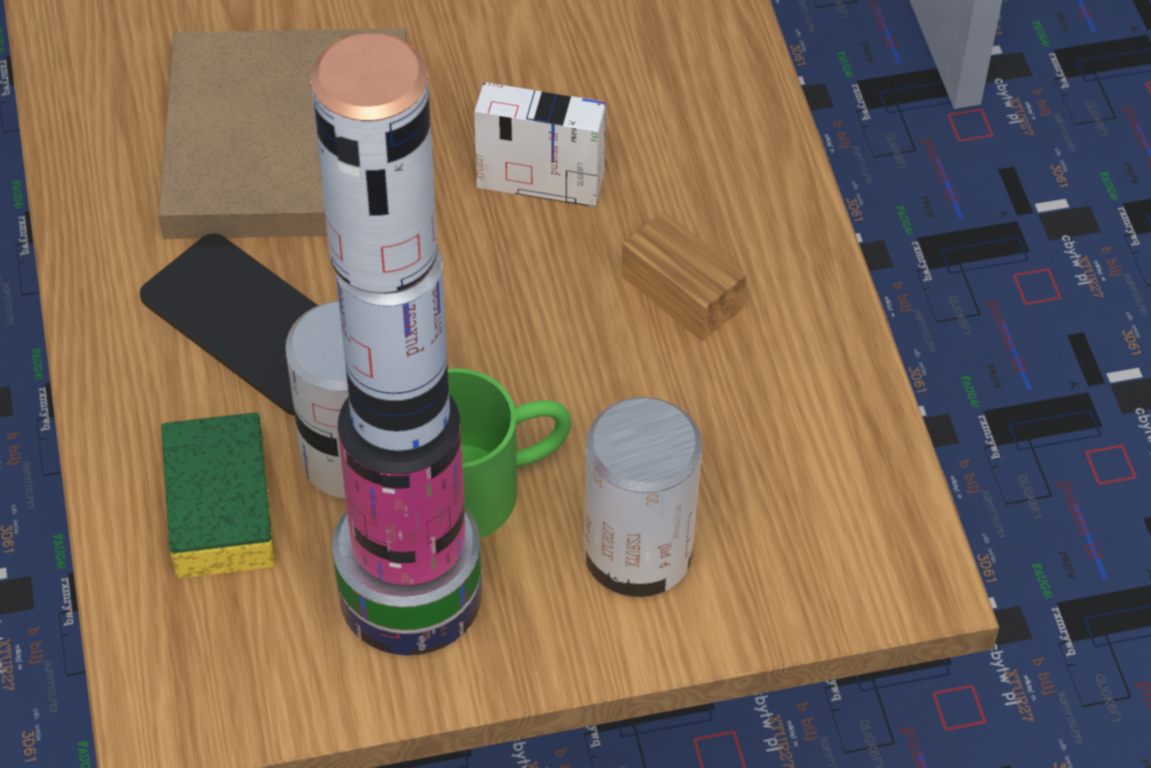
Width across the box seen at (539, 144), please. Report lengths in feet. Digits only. 0.3
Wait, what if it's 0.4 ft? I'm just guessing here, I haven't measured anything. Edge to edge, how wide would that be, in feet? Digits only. 0.3
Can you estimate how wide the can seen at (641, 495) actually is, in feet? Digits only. 0.2
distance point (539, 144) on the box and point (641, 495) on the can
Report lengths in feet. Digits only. 1.1
